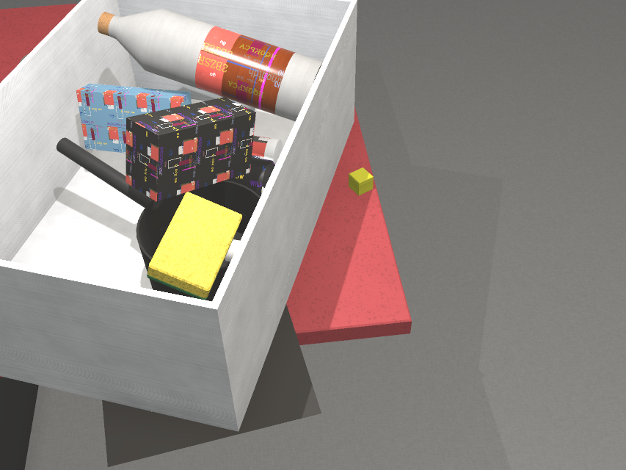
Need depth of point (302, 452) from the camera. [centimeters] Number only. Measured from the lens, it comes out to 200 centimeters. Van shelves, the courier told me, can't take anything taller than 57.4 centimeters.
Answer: 200
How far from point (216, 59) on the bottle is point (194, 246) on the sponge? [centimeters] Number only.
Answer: 31.7
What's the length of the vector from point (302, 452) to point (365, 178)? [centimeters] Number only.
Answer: 99.2
